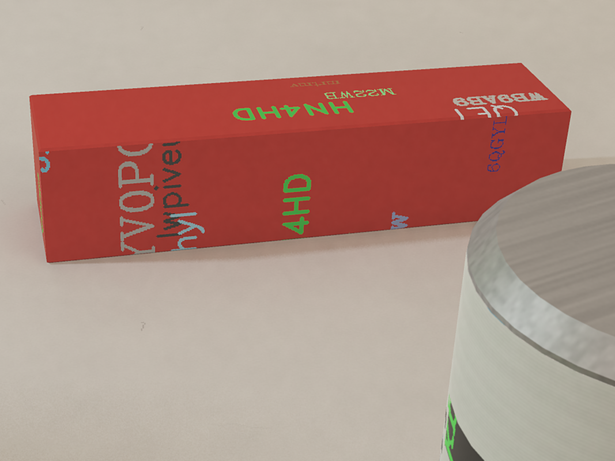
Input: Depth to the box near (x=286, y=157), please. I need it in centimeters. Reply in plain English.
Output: Measured from the camera, the box near (x=286, y=157) is 41 cm away.
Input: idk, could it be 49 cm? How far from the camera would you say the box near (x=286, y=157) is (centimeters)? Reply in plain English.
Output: The camera sees the box near (x=286, y=157) at a depth of 41 cm.
